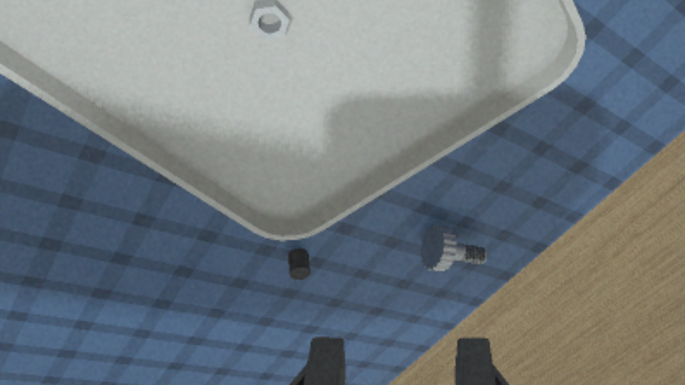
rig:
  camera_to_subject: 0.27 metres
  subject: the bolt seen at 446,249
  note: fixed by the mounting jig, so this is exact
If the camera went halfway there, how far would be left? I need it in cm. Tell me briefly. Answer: That would be 13.5 centimeters.
